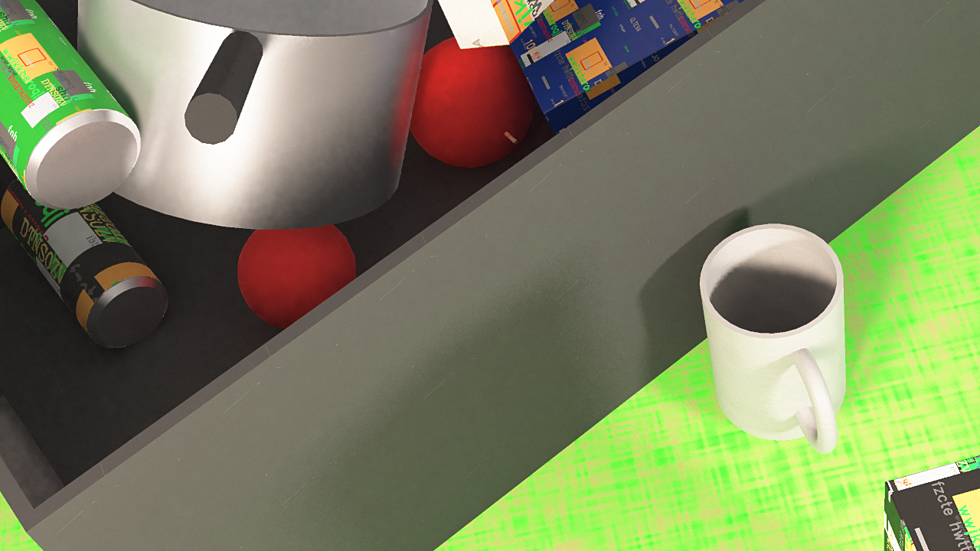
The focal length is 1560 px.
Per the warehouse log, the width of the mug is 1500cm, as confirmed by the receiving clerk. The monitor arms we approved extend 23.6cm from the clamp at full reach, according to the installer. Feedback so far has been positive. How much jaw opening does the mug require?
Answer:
It looks closer to 6.8cm, so I'd double-check that 1500cm.
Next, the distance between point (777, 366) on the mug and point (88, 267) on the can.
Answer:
41.7cm.
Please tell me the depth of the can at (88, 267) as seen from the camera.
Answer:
93.4cm.
